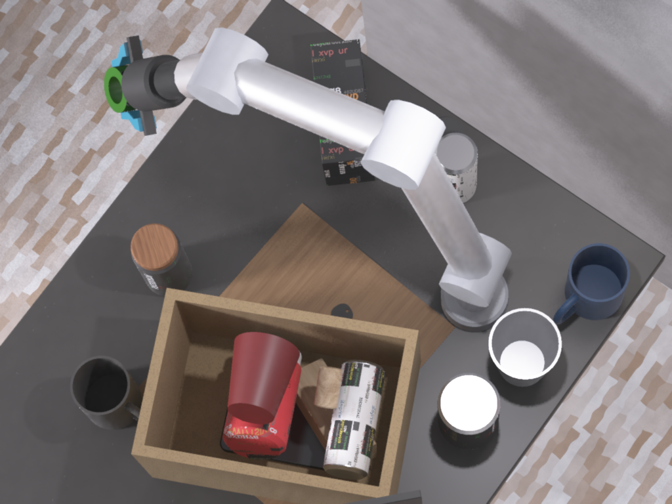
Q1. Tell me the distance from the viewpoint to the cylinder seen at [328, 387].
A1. about 236 cm

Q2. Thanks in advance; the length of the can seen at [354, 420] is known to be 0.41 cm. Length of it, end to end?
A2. It looks closer to 14 cm, so I'd double-check that 0.41 cm.

